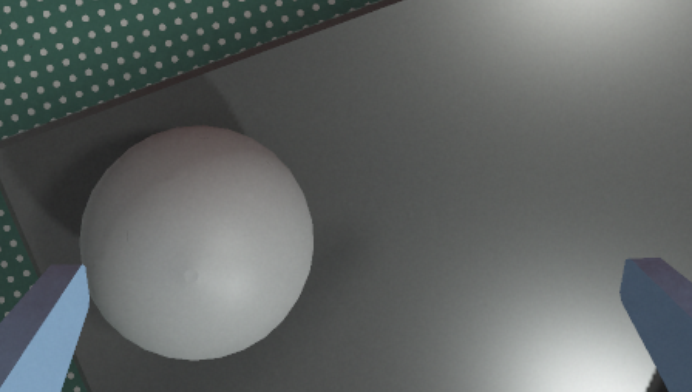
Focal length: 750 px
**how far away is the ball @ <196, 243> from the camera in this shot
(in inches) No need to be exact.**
Close to 6 in.

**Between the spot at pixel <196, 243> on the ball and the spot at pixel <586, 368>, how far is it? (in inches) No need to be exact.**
About 5 in.

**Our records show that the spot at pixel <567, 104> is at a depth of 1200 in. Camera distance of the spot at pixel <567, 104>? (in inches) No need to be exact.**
That 1200 in doesn't fit this picture. I'd estimate 9 in.

